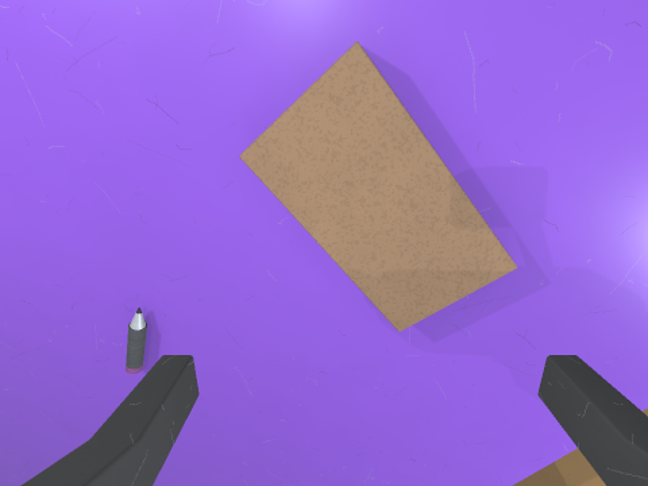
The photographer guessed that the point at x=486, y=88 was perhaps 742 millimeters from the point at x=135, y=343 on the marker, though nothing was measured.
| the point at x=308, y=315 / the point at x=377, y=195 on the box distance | 142 millimeters |
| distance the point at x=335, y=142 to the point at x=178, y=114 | 122 millimeters |
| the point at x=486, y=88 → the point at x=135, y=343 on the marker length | 376 millimeters |
